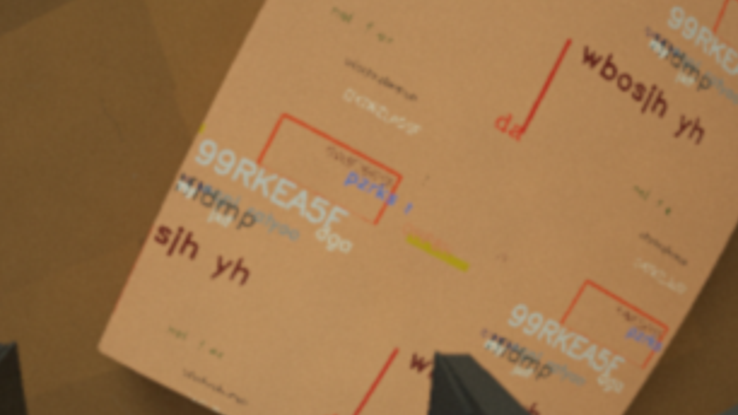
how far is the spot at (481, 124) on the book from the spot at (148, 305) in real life 8.8cm
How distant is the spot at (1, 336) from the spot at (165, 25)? 9.9cm
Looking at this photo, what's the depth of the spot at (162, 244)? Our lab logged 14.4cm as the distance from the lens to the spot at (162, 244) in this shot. 14.4cm
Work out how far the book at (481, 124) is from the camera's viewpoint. 14.5cm
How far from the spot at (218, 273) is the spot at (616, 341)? 10.2cm
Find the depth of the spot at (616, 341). 15.8cm
